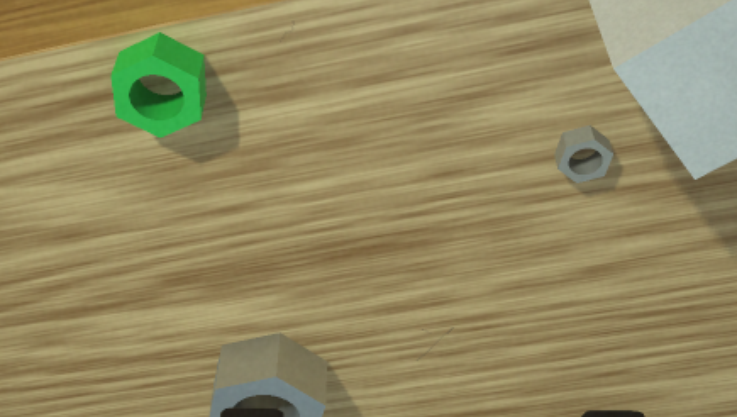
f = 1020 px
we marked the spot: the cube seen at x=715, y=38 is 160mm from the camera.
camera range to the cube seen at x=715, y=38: 160mm
